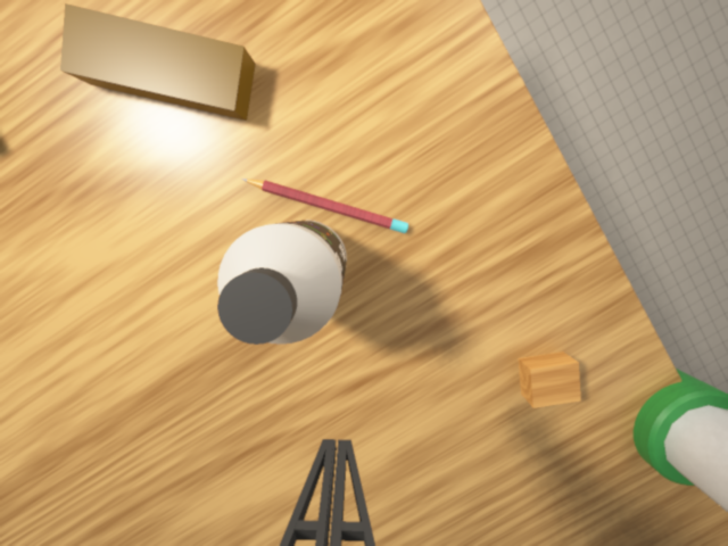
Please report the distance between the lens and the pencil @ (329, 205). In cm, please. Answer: 27.9
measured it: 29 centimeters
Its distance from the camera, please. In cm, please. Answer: 29
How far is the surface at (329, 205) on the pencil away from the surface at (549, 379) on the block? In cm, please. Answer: 23.4
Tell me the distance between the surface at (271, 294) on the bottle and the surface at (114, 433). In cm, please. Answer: 29.6
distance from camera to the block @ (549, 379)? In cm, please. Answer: 30.2
